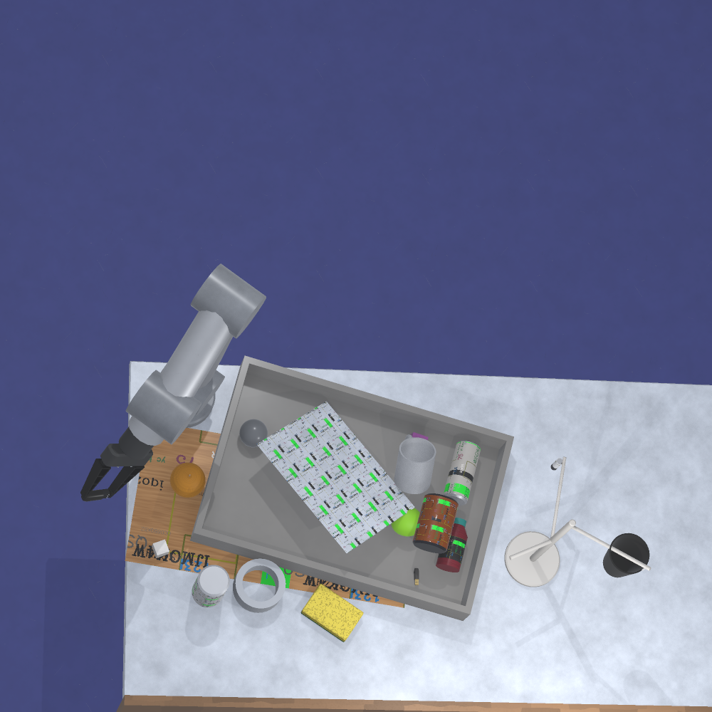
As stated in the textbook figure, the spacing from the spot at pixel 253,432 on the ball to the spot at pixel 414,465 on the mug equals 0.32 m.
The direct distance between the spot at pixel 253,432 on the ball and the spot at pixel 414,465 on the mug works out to 0.32 m.
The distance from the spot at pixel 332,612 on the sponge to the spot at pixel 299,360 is 1.03 m.
